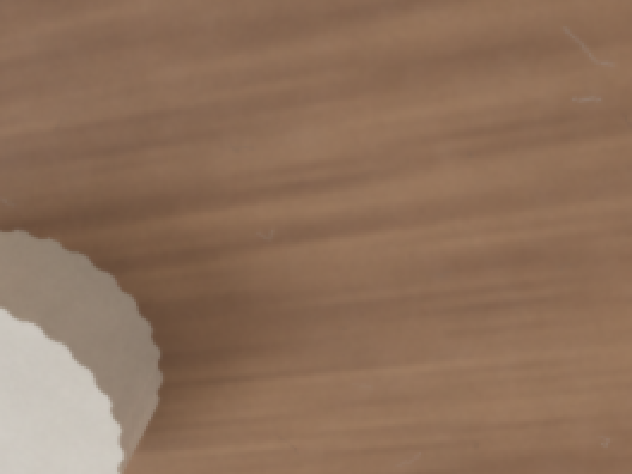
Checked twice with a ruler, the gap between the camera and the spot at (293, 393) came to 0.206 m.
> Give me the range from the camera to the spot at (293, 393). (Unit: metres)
The camera is 0.206 m from the spot at (293, 393).
